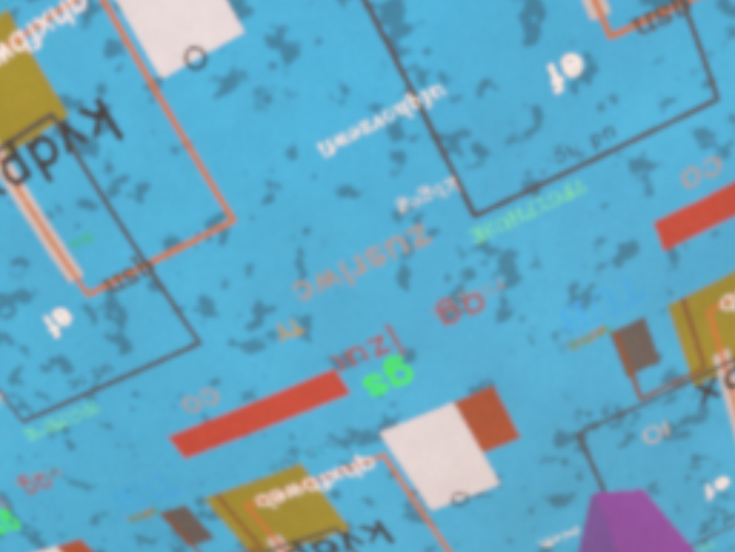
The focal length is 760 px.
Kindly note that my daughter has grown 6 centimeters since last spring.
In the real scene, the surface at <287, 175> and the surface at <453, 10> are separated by 6 centimeters, point to point.
